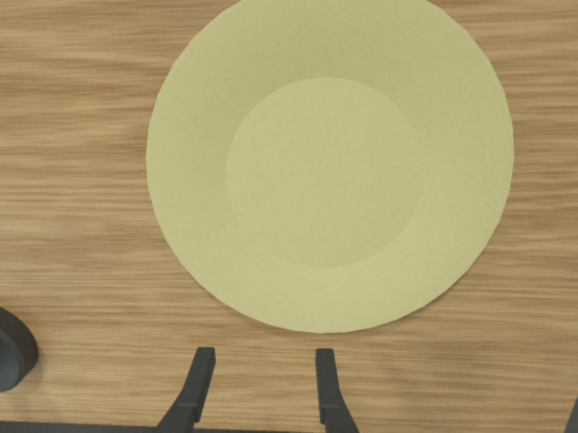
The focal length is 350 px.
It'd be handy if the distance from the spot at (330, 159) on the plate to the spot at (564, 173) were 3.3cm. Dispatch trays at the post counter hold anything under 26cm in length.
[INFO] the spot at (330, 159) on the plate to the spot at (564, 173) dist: 15.7cm
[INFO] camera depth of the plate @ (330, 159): 23.7cm
